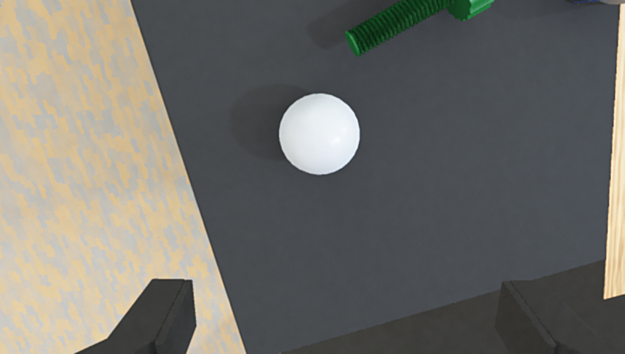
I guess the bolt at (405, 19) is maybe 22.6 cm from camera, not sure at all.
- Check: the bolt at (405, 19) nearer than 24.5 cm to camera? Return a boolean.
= false
